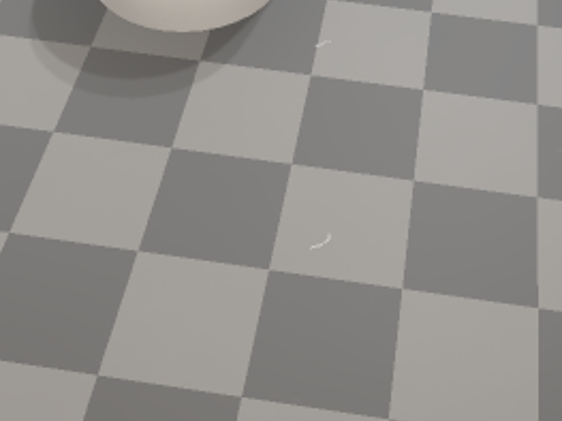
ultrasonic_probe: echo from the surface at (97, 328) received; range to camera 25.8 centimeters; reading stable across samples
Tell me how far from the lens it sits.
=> 25.8 centimeters.
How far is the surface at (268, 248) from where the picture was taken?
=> 27.4 centimeters.
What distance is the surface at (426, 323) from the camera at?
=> 25.6 centimeters.
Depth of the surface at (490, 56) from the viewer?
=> 32.5 centimeters.
